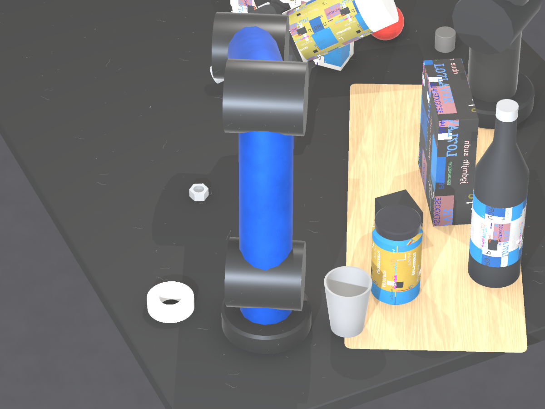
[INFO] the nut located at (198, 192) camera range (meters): 3.04
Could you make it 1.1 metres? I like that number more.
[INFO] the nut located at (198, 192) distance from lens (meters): 3.04
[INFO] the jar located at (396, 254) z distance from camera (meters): 2.79
